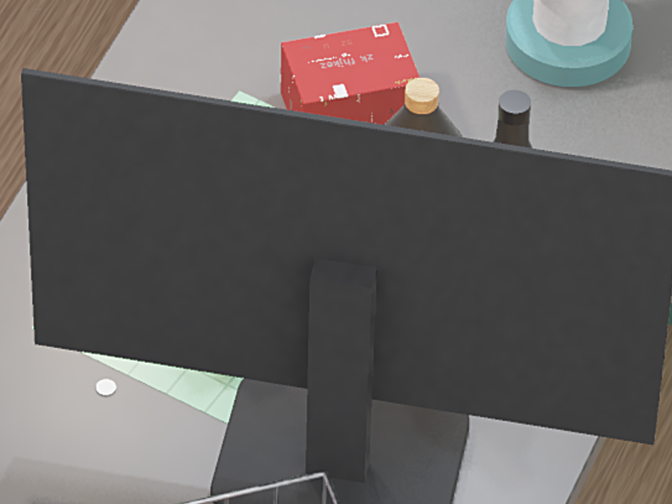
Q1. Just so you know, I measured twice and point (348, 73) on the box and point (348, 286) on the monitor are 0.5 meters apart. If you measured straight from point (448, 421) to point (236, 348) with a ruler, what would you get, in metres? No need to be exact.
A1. 0.2 meters.

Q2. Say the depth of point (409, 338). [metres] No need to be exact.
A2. 3.9 meters.

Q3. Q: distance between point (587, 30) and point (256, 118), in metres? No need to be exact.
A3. 0.7 meters.

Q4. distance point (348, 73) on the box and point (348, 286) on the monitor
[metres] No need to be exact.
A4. 0.5 meters.

